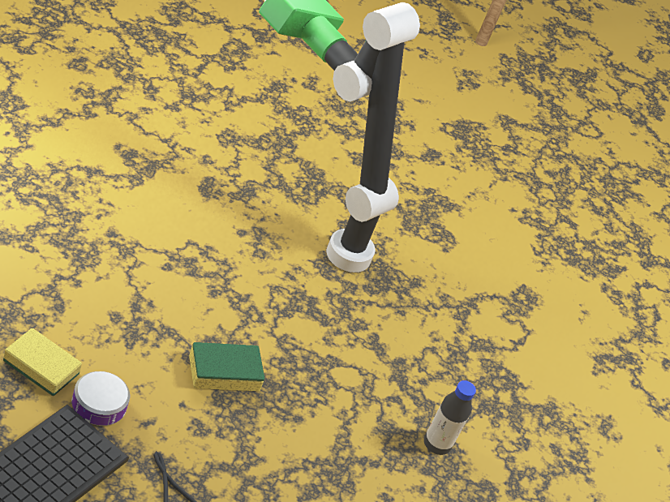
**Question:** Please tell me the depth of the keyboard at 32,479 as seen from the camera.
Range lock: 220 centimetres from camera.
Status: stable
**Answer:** 220 centimetres

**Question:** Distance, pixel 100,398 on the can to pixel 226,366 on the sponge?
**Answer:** 23 centimetres

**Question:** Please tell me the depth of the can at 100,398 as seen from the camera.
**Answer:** 232 centimetres

